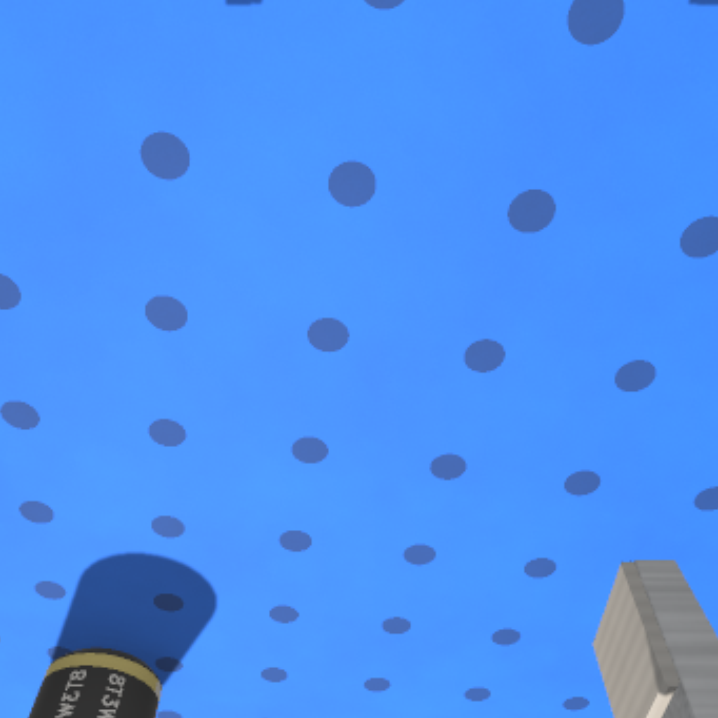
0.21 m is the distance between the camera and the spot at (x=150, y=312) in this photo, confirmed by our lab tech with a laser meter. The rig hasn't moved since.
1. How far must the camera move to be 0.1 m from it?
0.11 m
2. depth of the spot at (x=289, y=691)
0.34 m
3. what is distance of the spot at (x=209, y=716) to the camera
0.36 m
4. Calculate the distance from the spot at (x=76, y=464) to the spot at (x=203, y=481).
0.05 m
